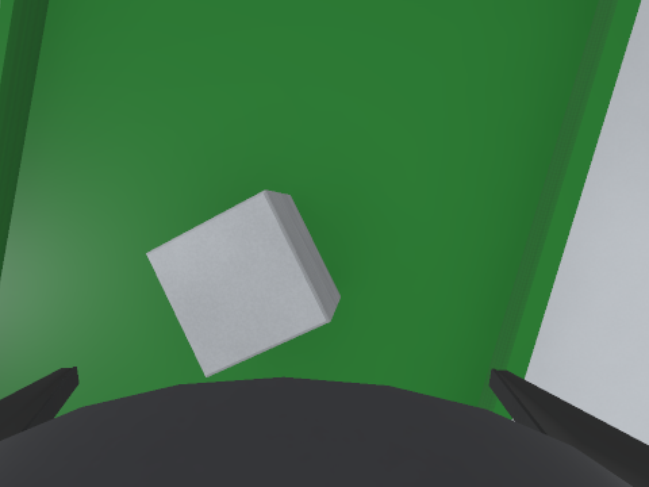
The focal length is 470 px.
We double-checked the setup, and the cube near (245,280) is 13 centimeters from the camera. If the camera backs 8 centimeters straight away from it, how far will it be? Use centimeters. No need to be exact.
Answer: 21
